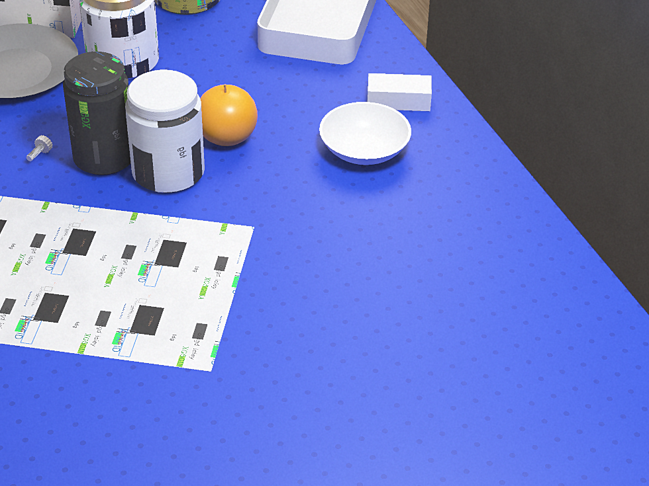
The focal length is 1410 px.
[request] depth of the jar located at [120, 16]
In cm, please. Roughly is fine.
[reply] 162
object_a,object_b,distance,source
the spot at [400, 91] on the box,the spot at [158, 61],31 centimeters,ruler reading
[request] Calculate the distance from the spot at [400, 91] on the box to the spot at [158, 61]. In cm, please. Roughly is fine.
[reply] 31
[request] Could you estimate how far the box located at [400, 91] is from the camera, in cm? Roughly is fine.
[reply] 166
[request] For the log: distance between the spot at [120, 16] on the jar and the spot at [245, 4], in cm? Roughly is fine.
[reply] 24
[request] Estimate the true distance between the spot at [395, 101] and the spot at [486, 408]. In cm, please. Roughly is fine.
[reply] 47
